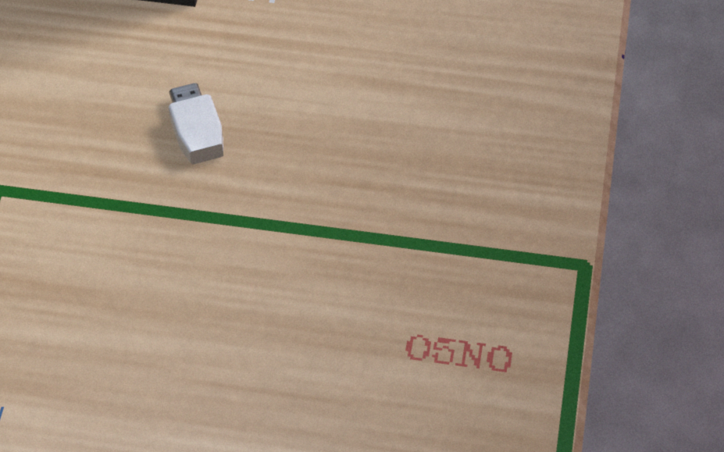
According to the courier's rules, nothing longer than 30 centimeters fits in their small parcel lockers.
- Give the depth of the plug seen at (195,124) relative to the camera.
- ~51.6 centimeters
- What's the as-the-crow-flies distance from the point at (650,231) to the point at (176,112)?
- ~98.7 centimeters
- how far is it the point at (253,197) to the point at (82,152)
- ~4.9 centimeters
